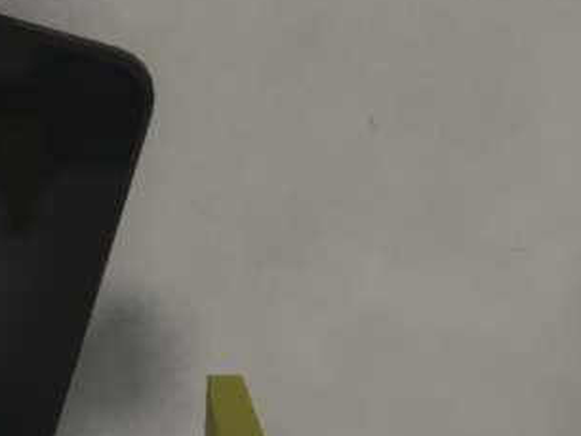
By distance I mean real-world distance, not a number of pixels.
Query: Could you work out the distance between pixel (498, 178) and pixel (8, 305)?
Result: 114 millimeters.
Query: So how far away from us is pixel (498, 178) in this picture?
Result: 199 millimeters.
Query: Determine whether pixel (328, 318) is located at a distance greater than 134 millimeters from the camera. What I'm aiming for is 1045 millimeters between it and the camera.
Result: Yes.
